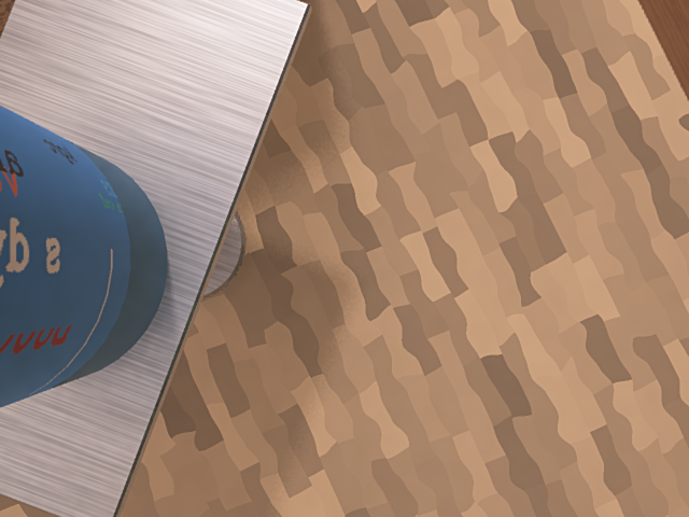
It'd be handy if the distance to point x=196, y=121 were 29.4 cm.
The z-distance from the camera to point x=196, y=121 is 23.1 cm.
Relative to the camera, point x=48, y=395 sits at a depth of 22.7 cm.
